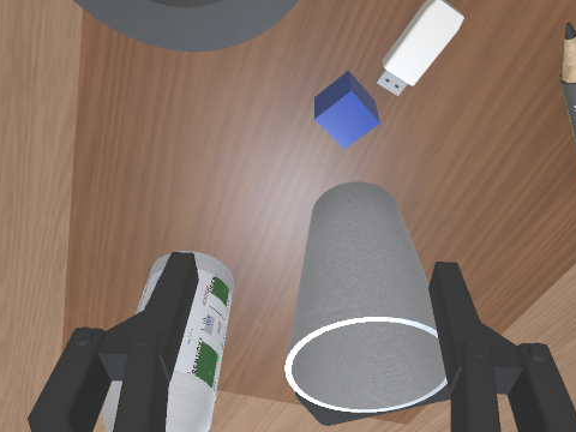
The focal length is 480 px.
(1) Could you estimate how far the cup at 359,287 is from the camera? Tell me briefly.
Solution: Roughly 21.7cm from the viewpoint.
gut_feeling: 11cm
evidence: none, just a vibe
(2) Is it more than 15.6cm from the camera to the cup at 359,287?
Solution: Yes
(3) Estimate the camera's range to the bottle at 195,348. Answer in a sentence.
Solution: The bottle at 195,348 sits about 28.5cm away.
